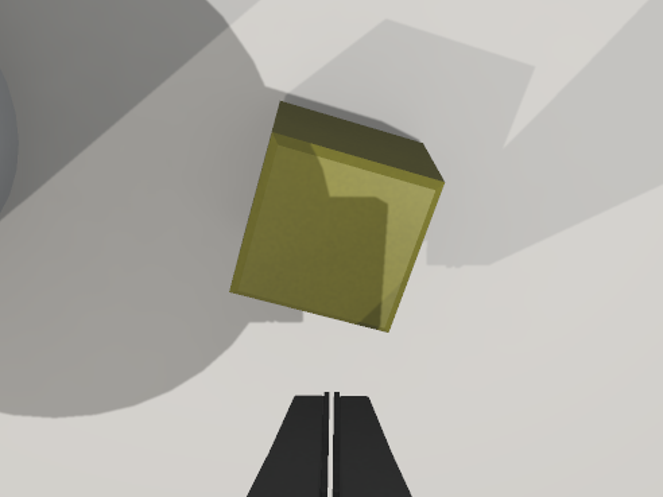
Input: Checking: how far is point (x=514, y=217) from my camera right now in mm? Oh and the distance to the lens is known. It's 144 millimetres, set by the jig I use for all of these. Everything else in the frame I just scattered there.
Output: 144 millimetres from the camera.
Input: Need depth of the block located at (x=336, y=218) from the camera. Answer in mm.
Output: 113 millimetres from the camera.
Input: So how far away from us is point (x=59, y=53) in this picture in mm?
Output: The camera is 130 millimetres from point (x=59, y=53).
